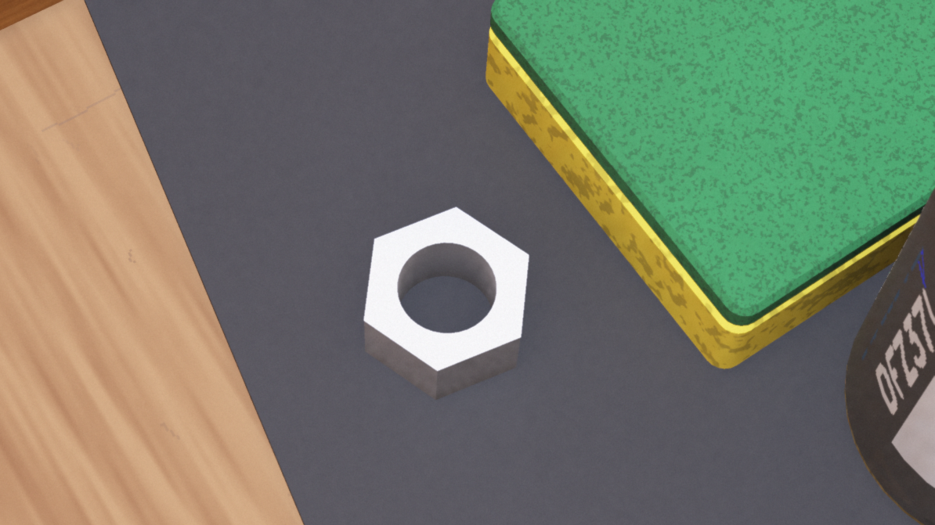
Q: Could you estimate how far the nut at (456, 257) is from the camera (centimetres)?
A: 34.9 centimeters.
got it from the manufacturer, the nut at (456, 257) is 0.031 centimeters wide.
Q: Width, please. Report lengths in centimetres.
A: It looks closer to 2.6 centimeters, so I'd double-check that 0.031 centimeters.
